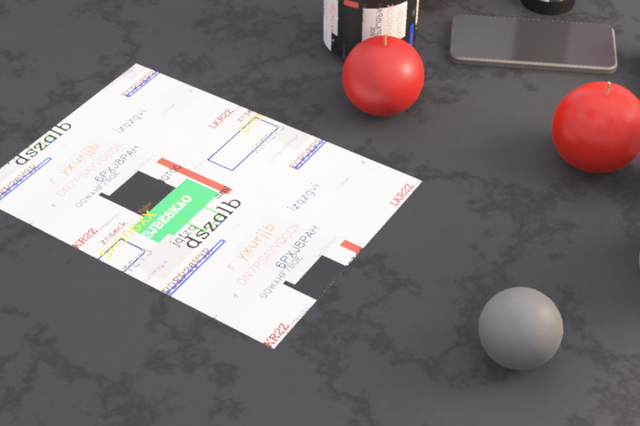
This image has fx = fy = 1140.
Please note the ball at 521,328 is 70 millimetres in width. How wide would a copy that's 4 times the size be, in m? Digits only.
0.28
